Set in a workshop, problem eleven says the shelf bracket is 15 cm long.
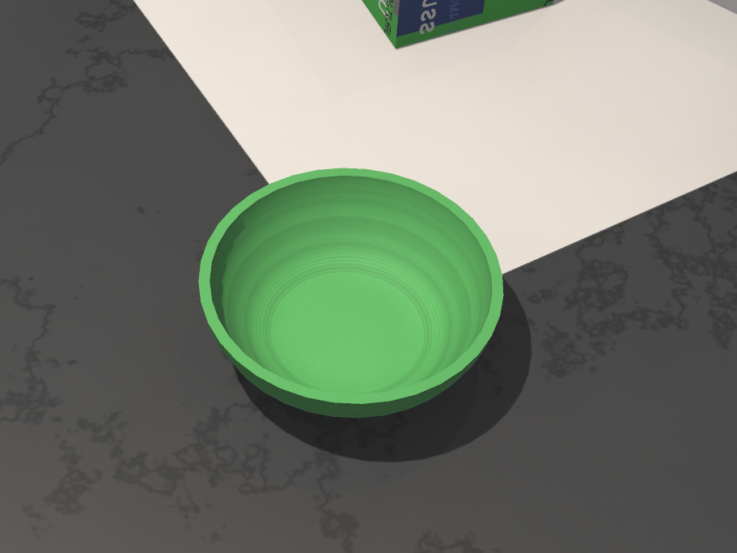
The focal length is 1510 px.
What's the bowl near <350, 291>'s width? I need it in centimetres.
The bowl near <350, 291>: about 8 cm.
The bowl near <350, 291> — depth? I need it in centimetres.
Approximately 44 cm.
